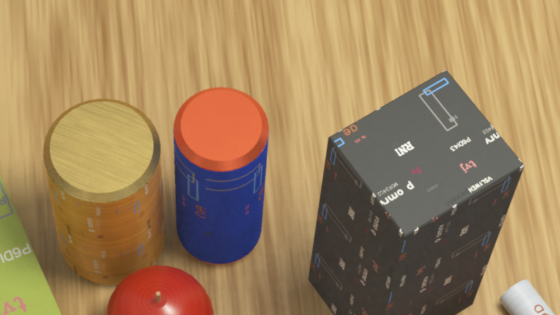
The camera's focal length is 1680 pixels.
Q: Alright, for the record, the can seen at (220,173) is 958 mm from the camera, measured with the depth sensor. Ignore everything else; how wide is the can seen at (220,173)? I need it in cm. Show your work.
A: Depth ≈ 95.8 cm (as stated)
Edges: (175, 175), (265, 175)
Span in pixels = 265 - 175 = 90 px
True span = depth × span in pixels / focal length = 95.8 × 90 / 1680 = 5.1 cm
